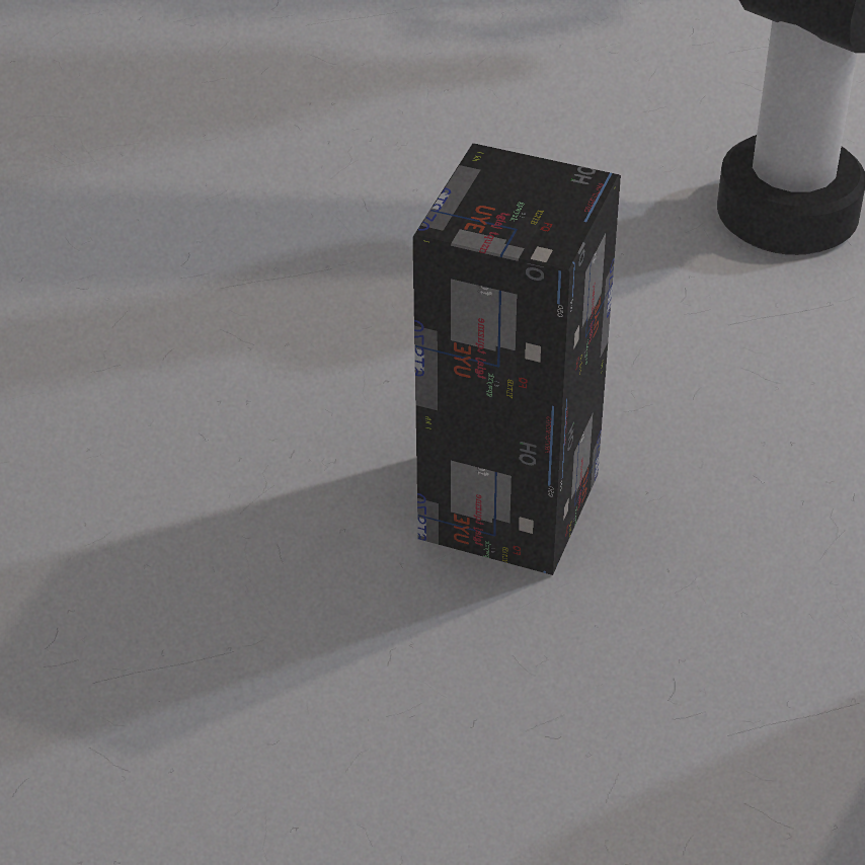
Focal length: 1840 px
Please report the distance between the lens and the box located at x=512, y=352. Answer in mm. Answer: 798 mm
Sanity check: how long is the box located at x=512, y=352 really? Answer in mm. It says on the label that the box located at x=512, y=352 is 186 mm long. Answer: 186 mm
